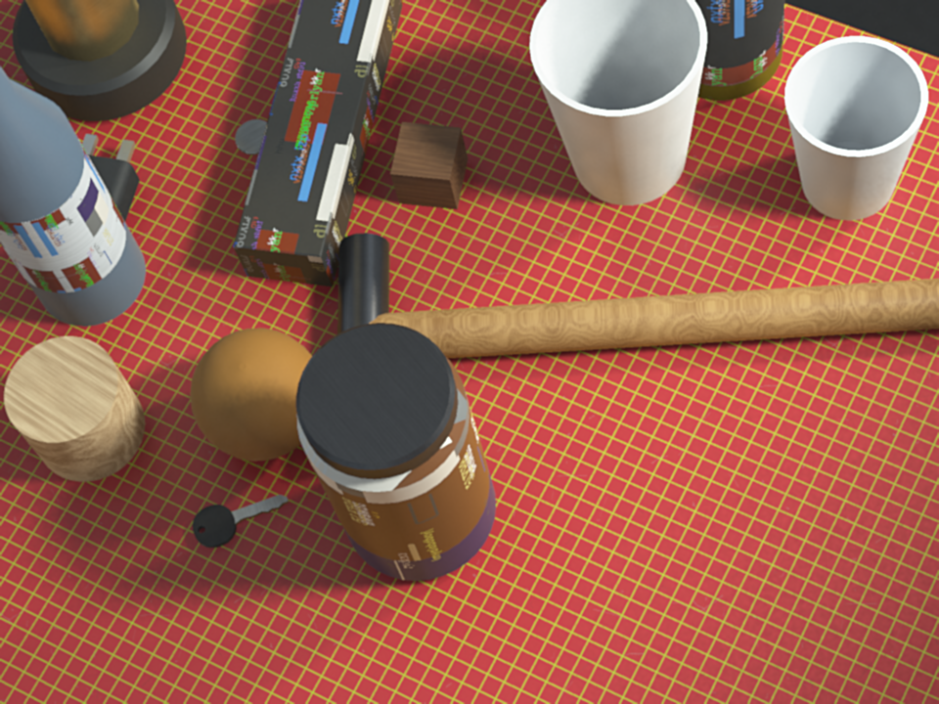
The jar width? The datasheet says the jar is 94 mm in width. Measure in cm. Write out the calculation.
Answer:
True span = 9.4 cm (given)
There's nothing to calculate: the width is 9.4 cm.
